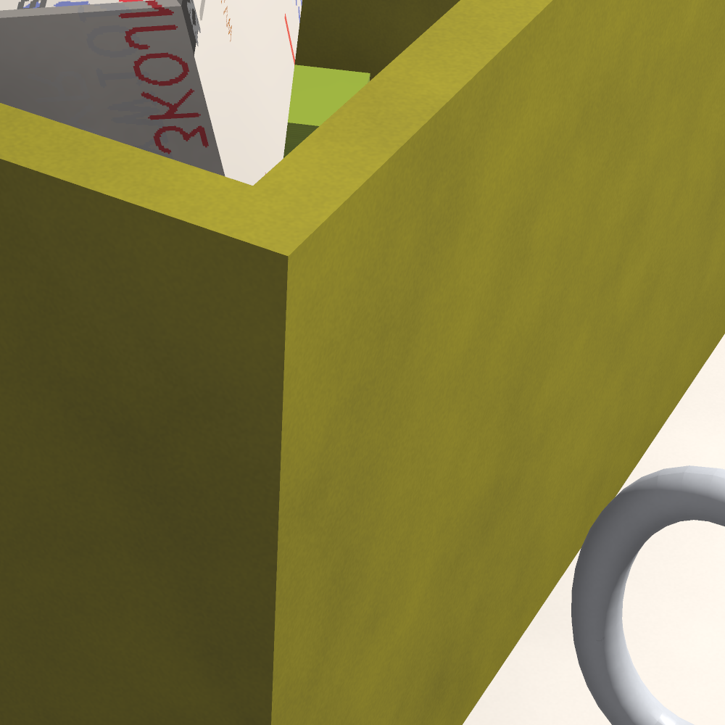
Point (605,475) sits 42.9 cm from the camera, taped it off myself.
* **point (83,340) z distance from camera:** 26.8 cm
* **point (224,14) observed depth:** 30.1 cm
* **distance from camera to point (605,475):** 42.9 cm
